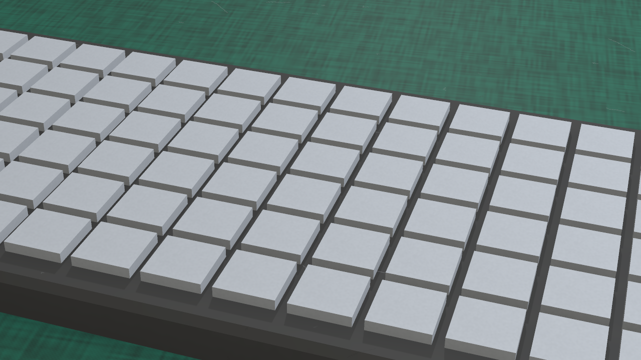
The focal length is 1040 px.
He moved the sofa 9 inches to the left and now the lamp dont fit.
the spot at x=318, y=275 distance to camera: 10 inches
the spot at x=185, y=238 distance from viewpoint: 11 inches
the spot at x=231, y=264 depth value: 10 inches
